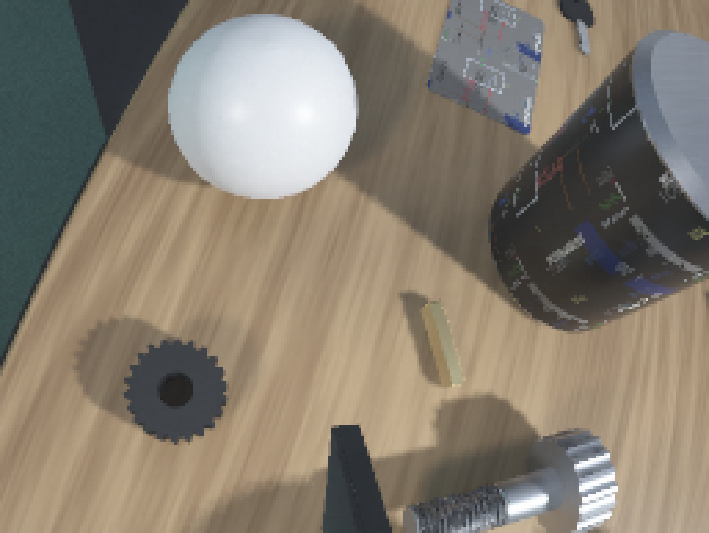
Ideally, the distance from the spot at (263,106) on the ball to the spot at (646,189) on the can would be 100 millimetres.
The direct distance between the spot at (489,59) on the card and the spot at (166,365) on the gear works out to 213 millimetres.
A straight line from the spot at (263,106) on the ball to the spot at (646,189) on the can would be 114 millimetres long.
